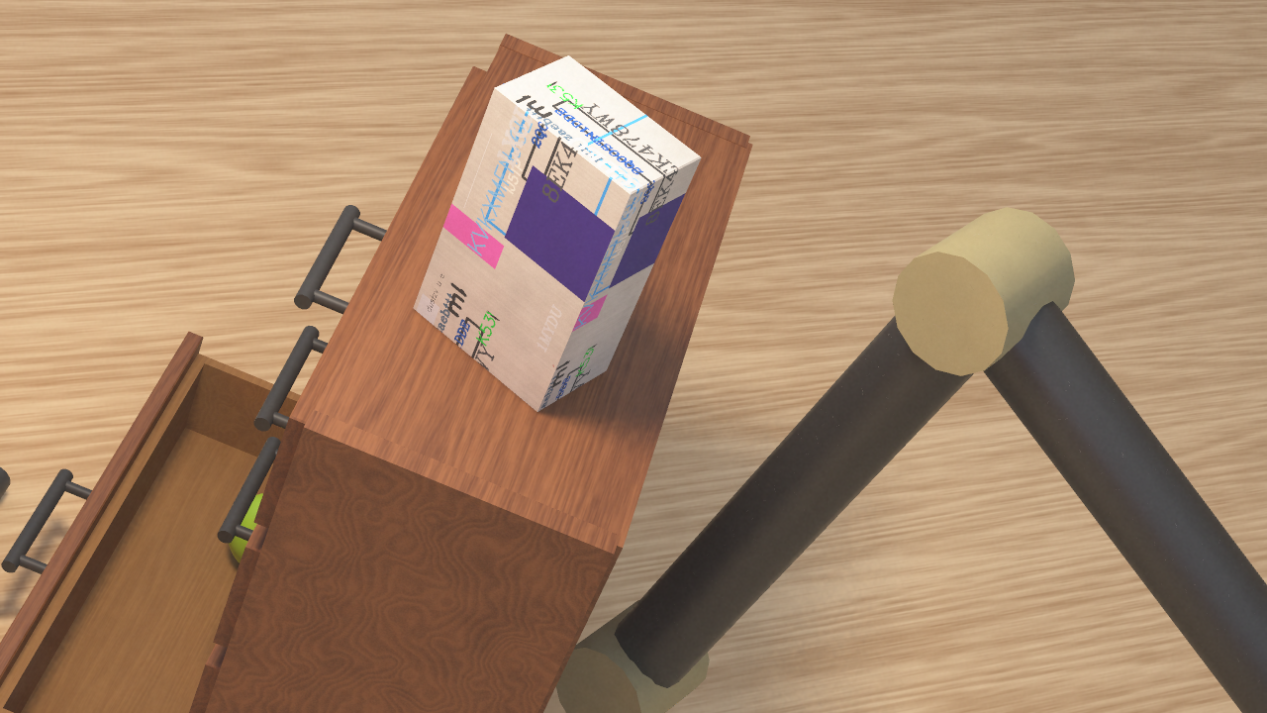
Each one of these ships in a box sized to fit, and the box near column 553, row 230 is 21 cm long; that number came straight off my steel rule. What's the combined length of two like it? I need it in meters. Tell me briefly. That comes to 0.42 metres.
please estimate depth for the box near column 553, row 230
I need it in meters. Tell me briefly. That's 1.57 metres.
